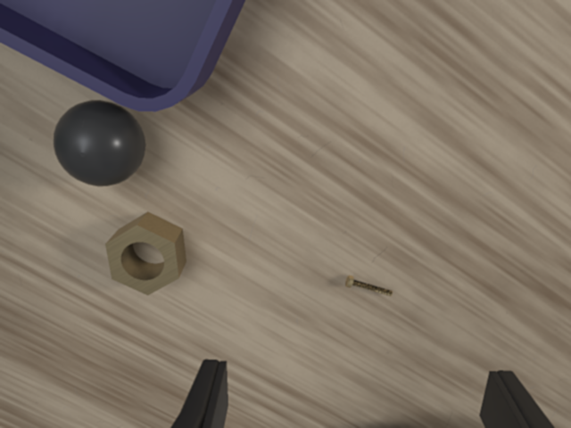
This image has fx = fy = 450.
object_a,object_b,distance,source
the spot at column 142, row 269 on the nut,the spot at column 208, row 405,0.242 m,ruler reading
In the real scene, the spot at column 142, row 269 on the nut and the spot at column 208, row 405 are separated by 0.242 m, point to point.
